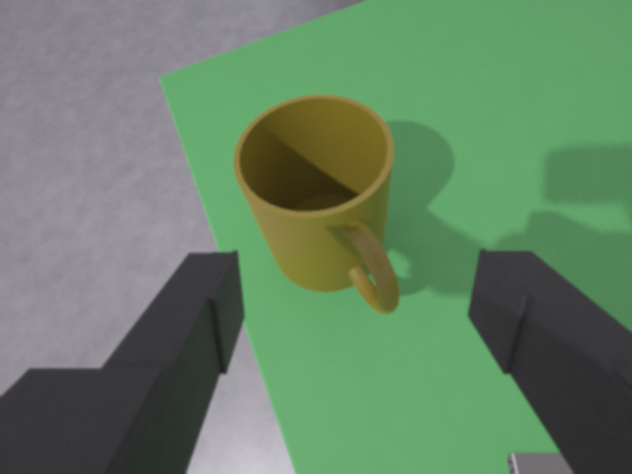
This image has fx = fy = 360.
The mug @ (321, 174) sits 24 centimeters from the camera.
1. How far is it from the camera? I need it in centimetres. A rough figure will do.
24 centimeters
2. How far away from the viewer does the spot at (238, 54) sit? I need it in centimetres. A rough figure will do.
~36 centimeters
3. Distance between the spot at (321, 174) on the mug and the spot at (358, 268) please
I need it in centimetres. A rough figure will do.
~7 centimeters
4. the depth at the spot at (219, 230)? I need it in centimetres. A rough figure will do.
~26 centimeters
